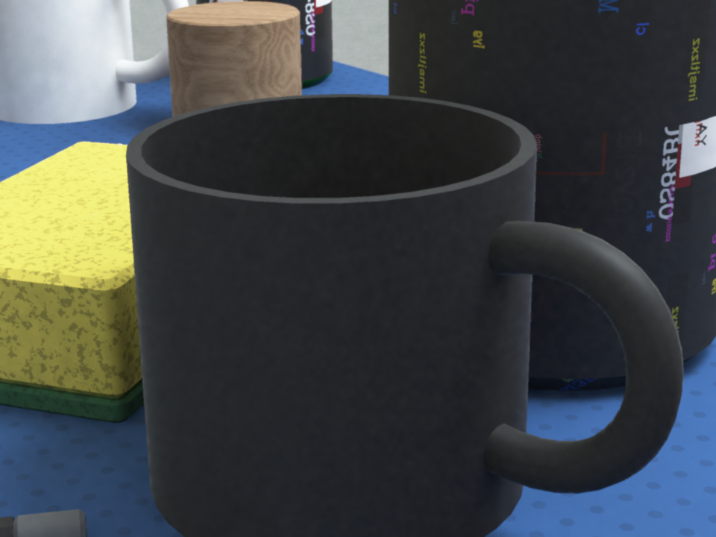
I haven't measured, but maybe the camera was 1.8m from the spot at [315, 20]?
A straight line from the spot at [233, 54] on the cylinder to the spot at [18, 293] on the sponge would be 0.25m long.
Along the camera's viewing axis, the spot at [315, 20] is 0.63m out.
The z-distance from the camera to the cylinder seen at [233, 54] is 0.54m.
